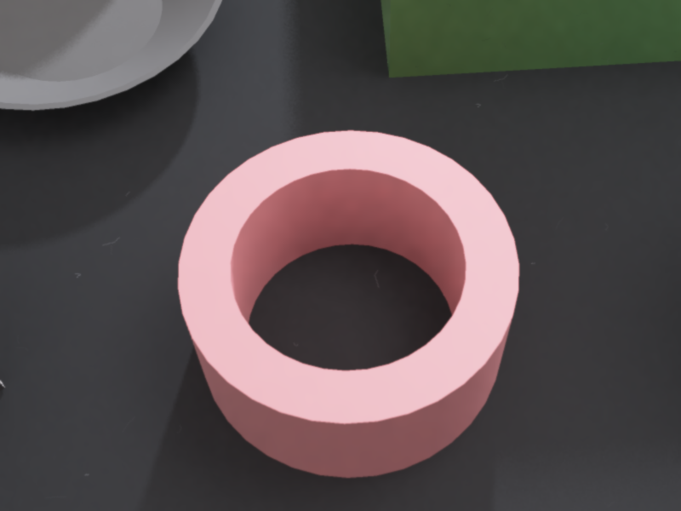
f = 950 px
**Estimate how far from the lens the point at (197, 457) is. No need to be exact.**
It's about 13 inches away.

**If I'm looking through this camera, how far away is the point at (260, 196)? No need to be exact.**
About 13 inches.

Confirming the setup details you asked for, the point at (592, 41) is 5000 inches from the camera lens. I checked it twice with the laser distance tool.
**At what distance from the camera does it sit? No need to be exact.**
Roughly 16 inches. The 5000 inches figure must have the wrong number or unit.

